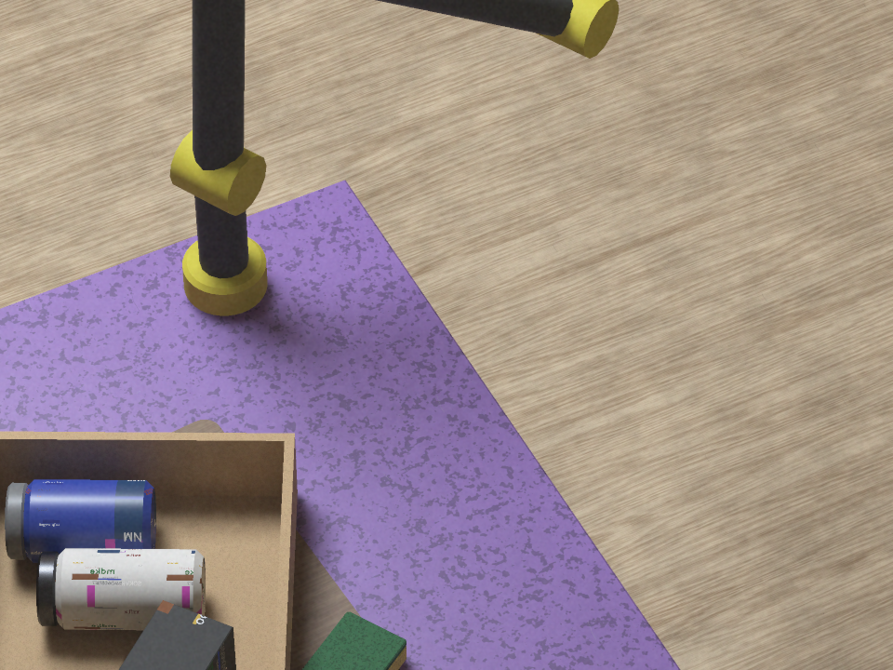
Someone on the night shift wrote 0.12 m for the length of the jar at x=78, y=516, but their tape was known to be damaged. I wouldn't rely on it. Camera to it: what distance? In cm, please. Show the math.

Actual size: about 12.0 cm
Edges: (5, 521), (155, 521)
Size in pixels = 155 - 5 = 150 px
Focal length: about 3660 px
Depth = focal length * actual size / size in pixels = 3660 * 12.0 / 150 = 292.8 cm
